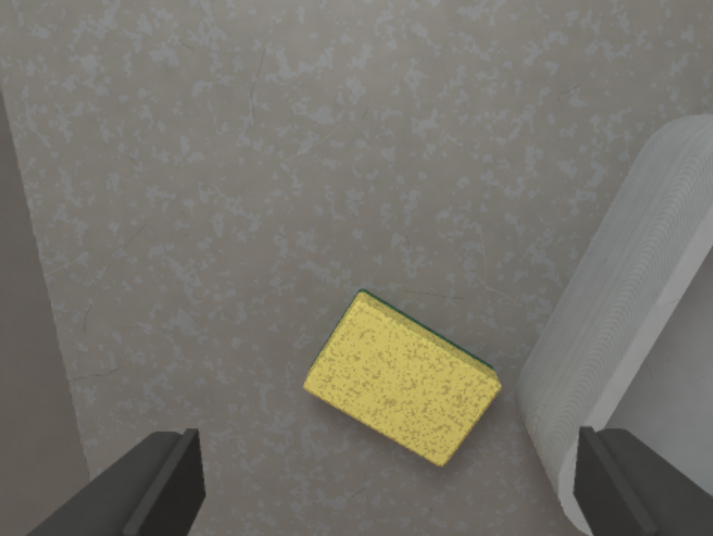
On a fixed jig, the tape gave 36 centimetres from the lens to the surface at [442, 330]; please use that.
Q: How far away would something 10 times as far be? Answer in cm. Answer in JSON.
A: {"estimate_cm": 360}
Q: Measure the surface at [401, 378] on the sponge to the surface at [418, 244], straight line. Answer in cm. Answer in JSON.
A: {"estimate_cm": 7.9}
